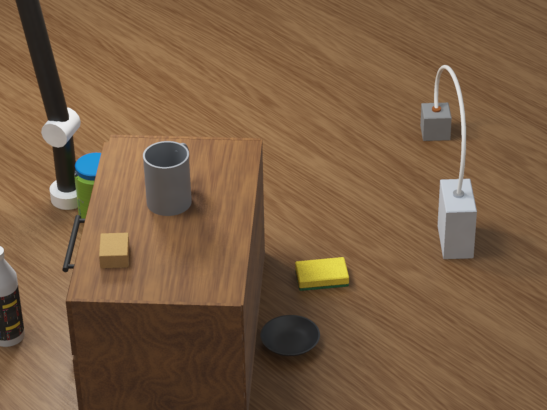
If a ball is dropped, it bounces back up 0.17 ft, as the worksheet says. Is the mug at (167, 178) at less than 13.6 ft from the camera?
Yes.

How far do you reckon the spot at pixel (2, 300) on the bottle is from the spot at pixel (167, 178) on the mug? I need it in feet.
Around 1.3 ft.

